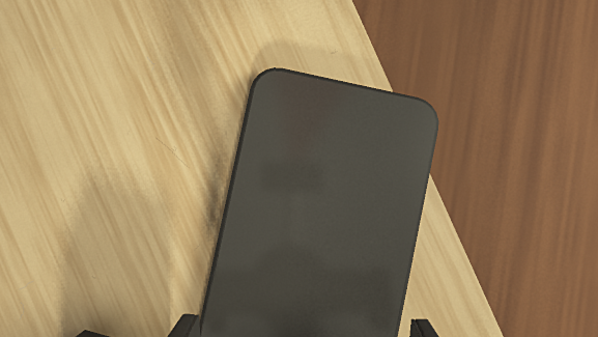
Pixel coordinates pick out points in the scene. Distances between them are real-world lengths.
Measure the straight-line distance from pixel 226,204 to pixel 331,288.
5.2 cm

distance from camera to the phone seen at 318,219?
13.4 cm

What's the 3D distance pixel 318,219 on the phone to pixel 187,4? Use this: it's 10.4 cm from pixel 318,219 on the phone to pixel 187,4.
10.4 cm

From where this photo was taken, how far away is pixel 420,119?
13.5 cm

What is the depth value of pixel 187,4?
14.3 cm

